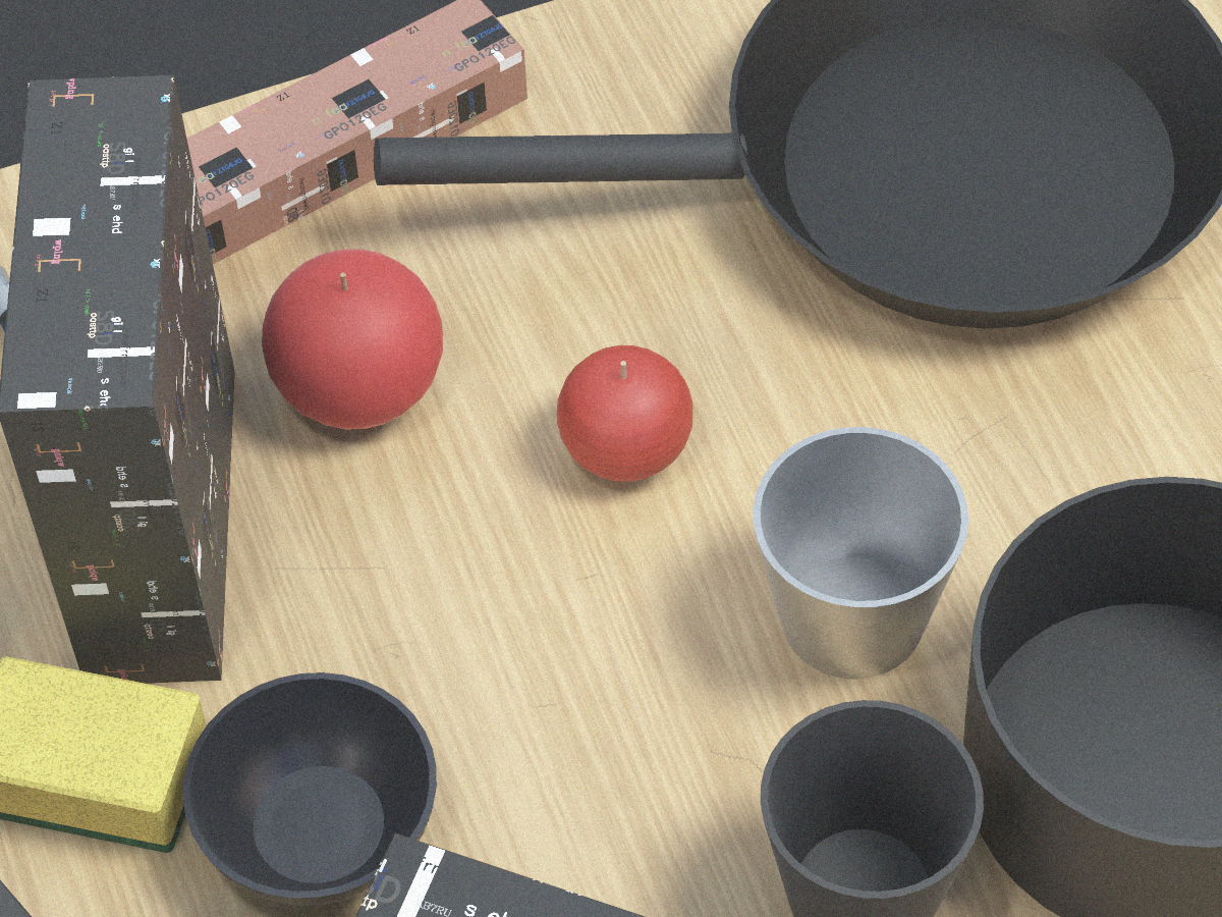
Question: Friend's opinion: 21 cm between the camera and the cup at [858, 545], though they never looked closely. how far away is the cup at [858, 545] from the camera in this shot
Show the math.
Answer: Actual size ≈ 8.7 cm
Endpoints: (767, 577), (967, 520)
Size in the image = sqrt((967 - 767)^2 + (577 - 520)^2) = 208 px
Focal length ≈ 3170 px
Distance = focal length * actual size / size in the image = 3170 * 8.7 / 208 = 132.6 cm
